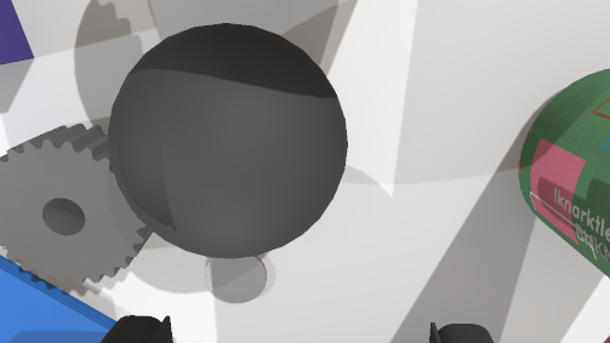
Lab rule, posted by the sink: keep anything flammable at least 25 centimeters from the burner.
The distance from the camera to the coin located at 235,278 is 18.2 centimeters.
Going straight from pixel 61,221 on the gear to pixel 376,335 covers 13.5 centimeters.
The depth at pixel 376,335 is 19.5 centimeters.
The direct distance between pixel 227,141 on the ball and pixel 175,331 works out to 12.8 centimeters.
